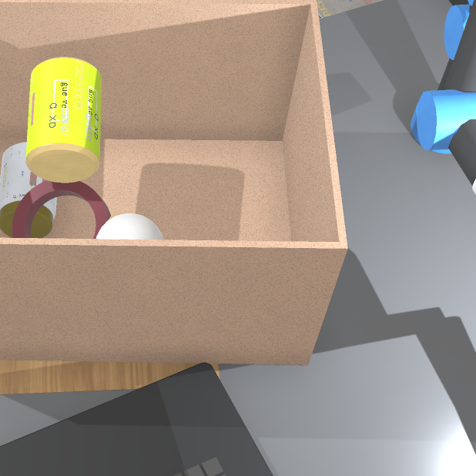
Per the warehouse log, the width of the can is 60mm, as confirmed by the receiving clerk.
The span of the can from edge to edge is 60mm.
